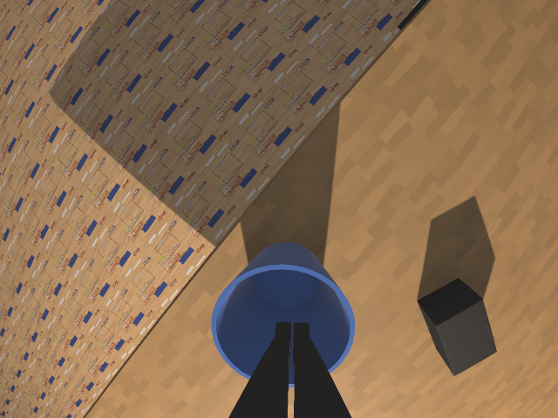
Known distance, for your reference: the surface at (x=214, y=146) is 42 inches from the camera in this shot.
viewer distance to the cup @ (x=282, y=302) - 11.5 inches
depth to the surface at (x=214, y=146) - 42 inches
